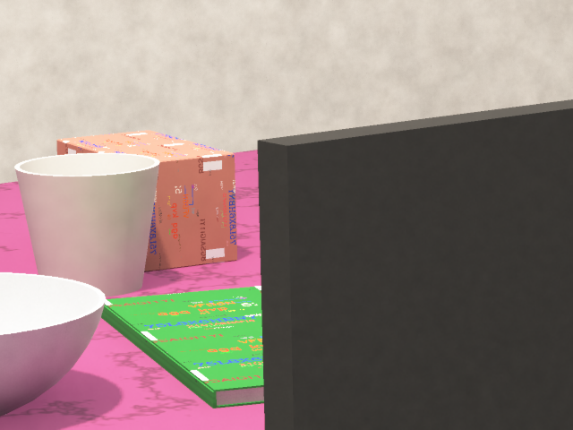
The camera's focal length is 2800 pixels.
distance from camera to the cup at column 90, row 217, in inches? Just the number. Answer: 68.5
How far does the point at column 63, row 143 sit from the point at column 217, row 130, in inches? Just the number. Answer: 114.5
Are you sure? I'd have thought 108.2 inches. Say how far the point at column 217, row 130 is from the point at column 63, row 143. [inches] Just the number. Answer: 114.5
